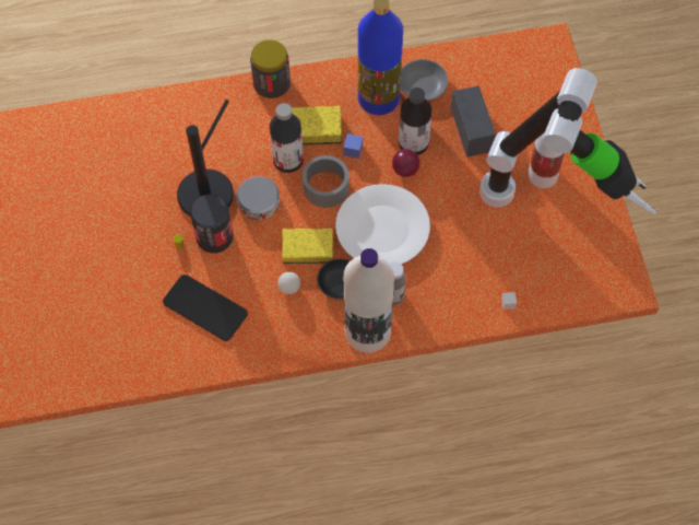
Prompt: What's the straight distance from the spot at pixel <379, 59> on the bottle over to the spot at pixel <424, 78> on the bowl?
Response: around 23 centimetres

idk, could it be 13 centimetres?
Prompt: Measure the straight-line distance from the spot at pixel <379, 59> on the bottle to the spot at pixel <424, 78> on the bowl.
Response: around 23 centimetres

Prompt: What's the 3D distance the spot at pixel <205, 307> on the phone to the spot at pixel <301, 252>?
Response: around 21 centimetres

